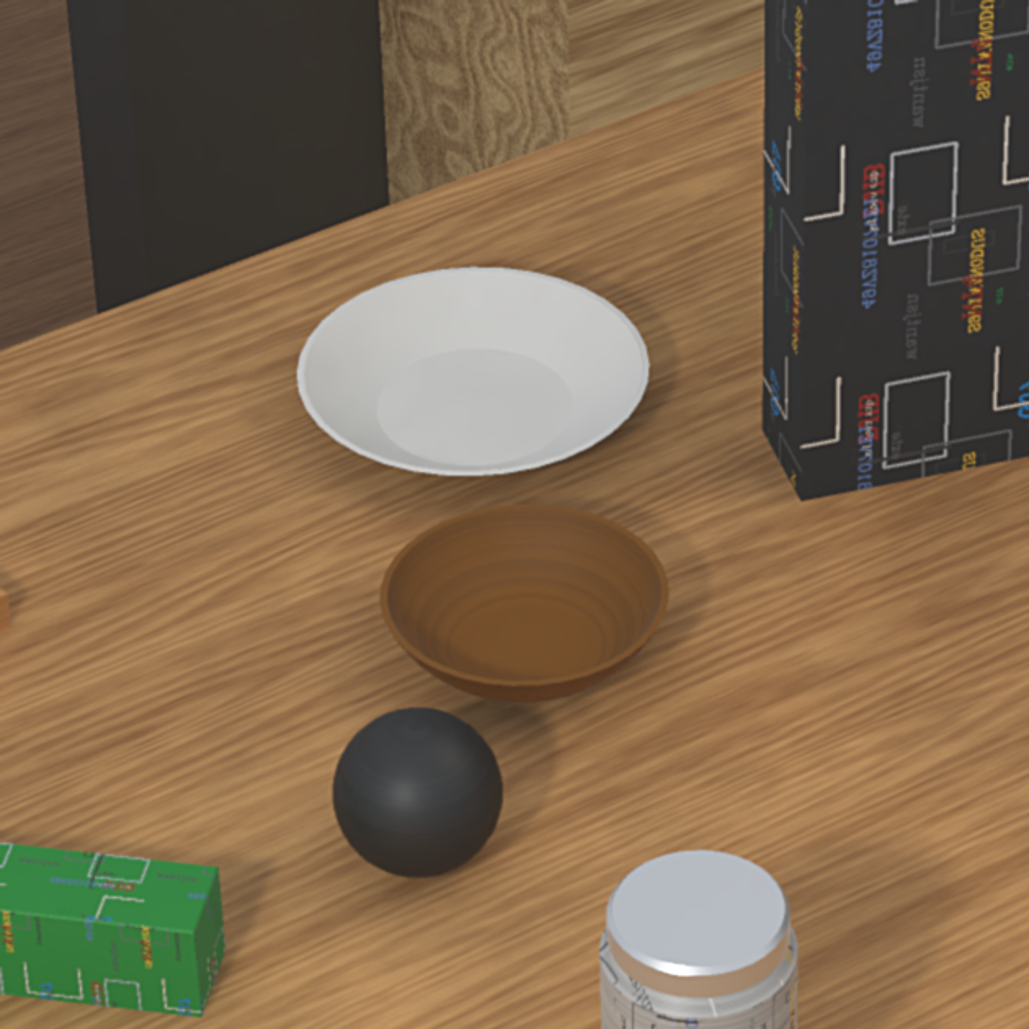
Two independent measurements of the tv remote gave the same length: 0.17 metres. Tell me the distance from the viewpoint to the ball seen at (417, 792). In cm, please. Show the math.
Actual span ~ 6.6 cm
Edge pixels: (332, 792), (502, 792)
Apparent span = 502 - 332 = 170 px
Focal length ~ 4900 px
Depth = focal length * actual span / apparent span = 4900 * 6.6 / 170 = 190.2 cm
